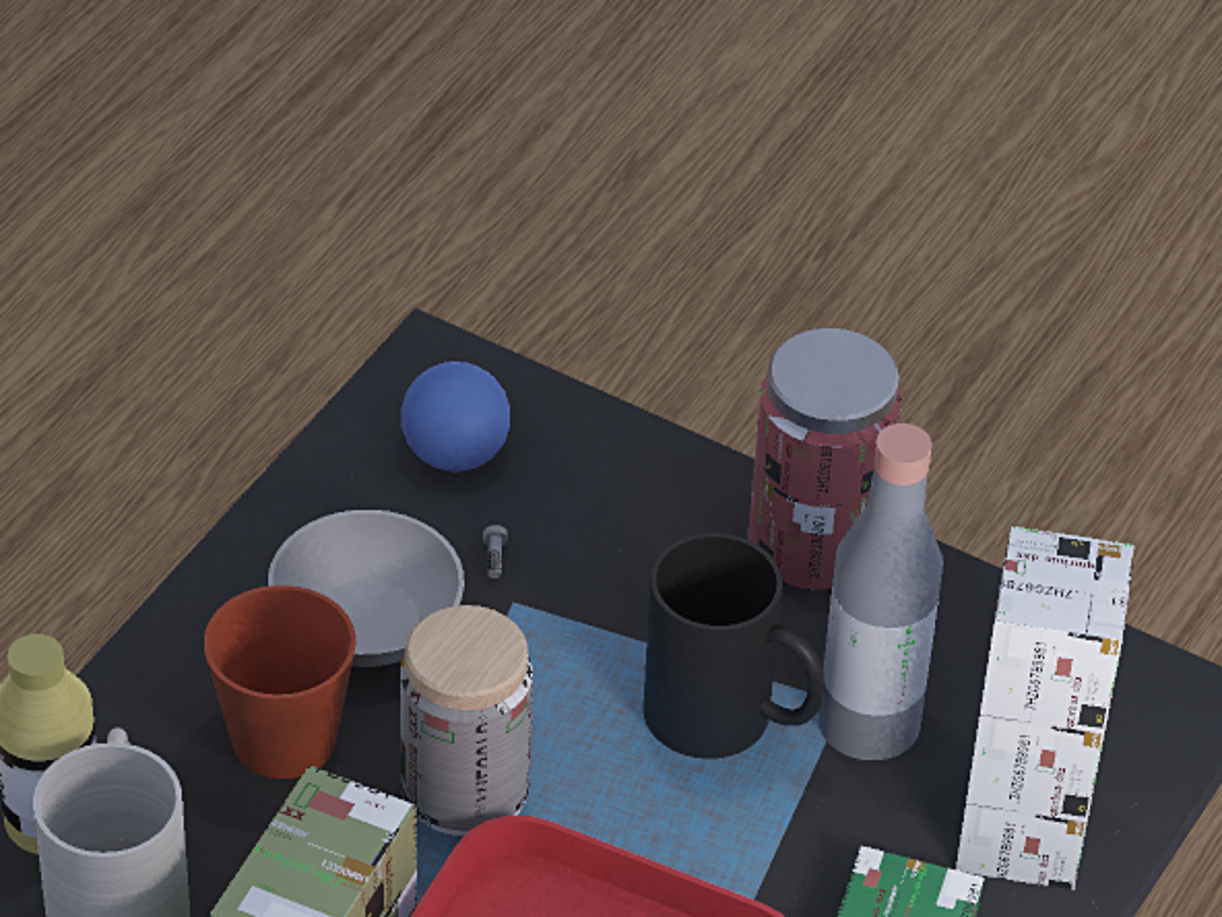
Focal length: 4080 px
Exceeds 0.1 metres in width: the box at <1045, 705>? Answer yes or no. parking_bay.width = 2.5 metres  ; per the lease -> no
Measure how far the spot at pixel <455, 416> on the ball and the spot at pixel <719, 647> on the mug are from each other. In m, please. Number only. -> 0.27
